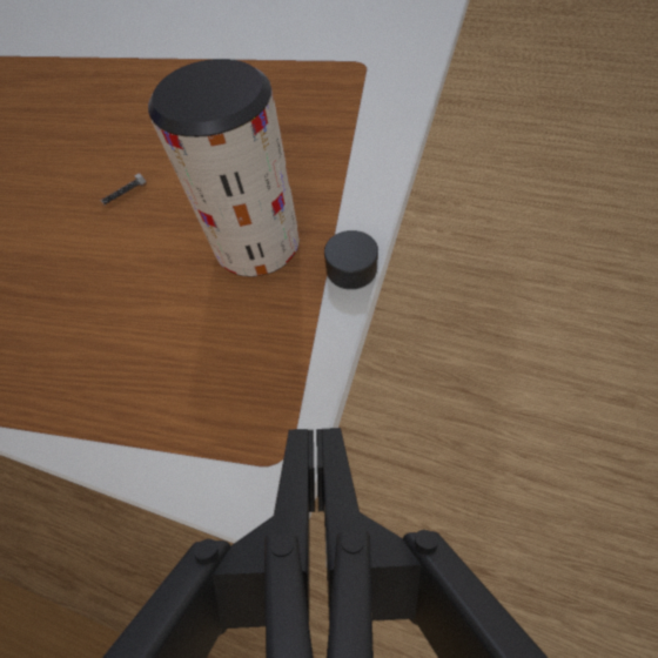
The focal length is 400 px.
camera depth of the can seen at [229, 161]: 211 millimetres
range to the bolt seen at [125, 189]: 348 millimetres
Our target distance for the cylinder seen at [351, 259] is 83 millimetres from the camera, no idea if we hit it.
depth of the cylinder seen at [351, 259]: 275 millimetres
